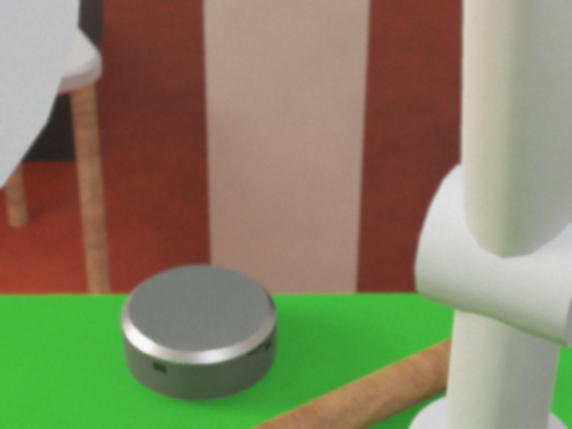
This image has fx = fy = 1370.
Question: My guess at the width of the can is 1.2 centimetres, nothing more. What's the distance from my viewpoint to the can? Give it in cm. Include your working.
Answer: Physical span: about 8.3 cm
Edge pixels: (121, 333), (276, 333)
Span in the image = 276 - 121 = 155 px
Distance from the camera = focal length * physical span / span in the image = 1370 * 8.3 / 155 = 73.4 cm
